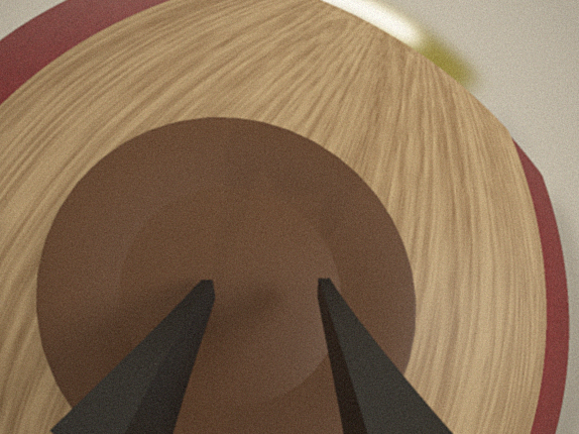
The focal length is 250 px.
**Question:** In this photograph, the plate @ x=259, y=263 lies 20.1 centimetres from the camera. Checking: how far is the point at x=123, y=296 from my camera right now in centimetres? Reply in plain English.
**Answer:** Along the camera's viewing axis, the point at x=123, y=296 is 15.7 centimetres out.

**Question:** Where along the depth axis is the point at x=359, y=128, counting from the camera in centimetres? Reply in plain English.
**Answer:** The point at x=359, y=128 sits 32.4 centimetres from the camera.

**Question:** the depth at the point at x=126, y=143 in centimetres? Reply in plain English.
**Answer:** Relative to the camera, the point at x=126, y=143 sits at a depth of 18.6 centimetres.

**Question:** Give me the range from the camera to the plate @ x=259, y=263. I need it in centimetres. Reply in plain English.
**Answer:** The plate @ x=259, y=263 sits 20.1 centimetres from the camera.

